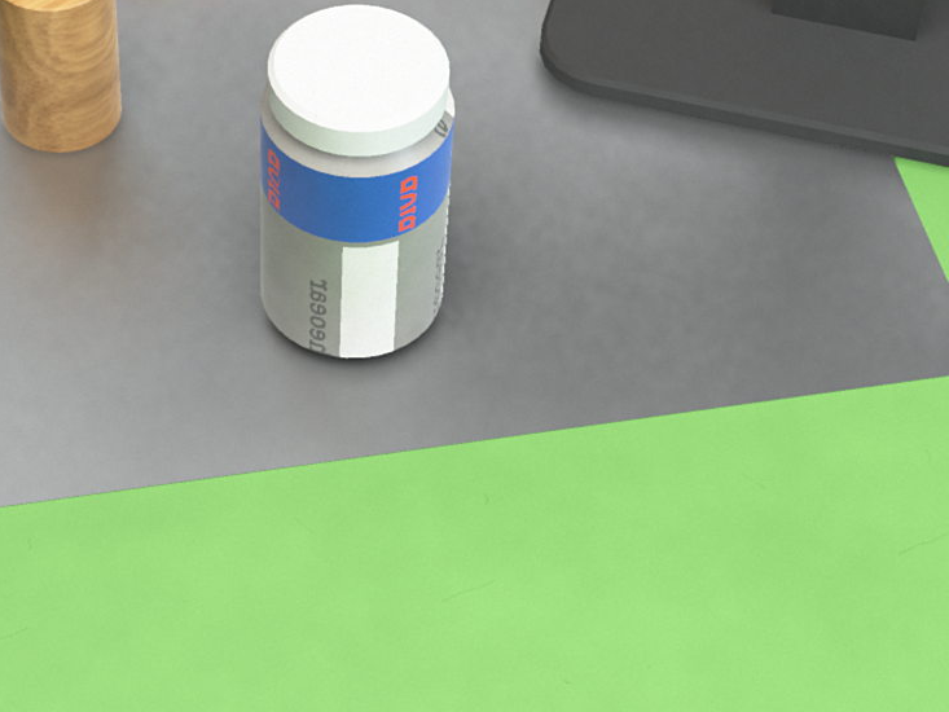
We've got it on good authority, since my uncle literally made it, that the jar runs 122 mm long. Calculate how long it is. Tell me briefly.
Along its longest axis, the jar measures 122 mm.
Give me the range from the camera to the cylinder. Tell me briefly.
The camera is separated from the cylinder by 1007 mm.
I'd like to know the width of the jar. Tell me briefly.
Measured across, the jar comes to 61 mm.
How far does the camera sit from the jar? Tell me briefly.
Relative to the camera, the jar sits at a depth of 914 mm.
